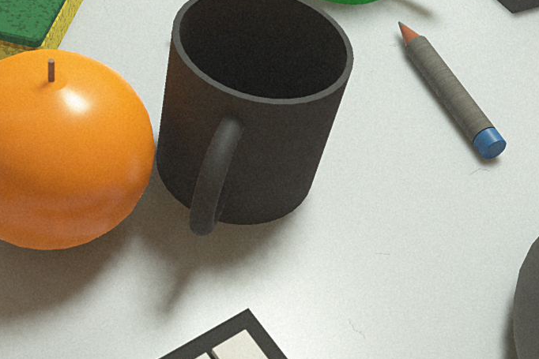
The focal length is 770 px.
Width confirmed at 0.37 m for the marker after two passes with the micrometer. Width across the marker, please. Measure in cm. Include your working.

0.37 m can't be right, so I'll go by the picture.
Depth ≈ 45.4 cm
Endpoints: (438, 96), (458, 81)
Size in the image = √((458 - 438)² + (96 - 81)²) = 25 px
Actual size = depth · size in the image / focal length = 45.4 · 25 / 770 = 1.5 cm
